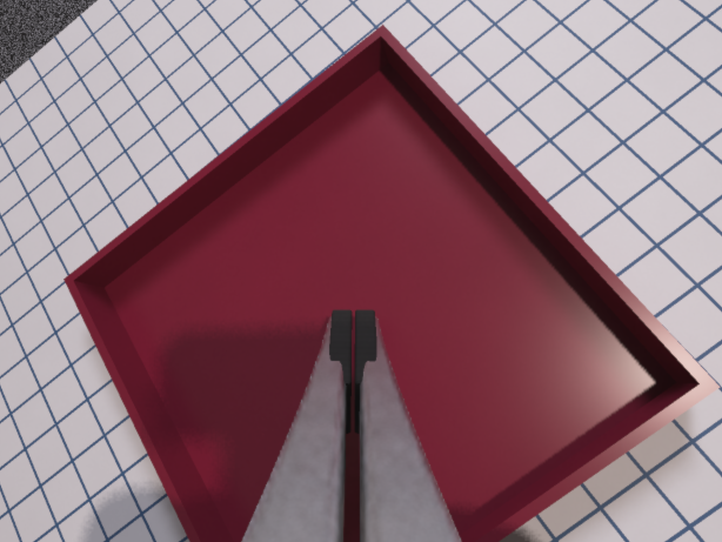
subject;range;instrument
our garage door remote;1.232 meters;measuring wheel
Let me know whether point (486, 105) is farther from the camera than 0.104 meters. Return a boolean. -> true
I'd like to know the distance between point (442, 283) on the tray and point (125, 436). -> 0.125 meters
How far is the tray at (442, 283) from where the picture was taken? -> 0.153 meters
